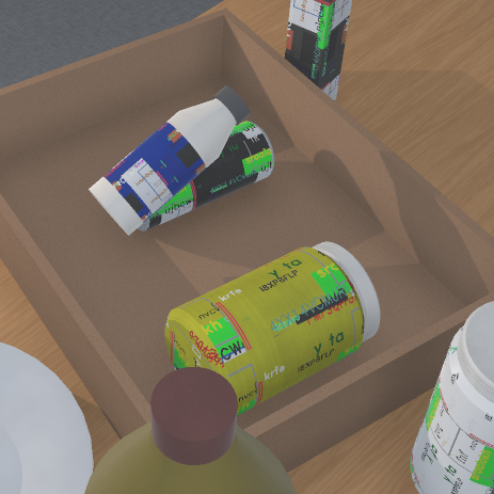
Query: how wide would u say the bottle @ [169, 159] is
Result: approximately 46 millimetres
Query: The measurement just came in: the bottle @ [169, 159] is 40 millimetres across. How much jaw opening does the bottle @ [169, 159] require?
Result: 40 millimetres
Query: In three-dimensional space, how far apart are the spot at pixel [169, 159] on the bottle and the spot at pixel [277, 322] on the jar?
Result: approximately 140 millimetres
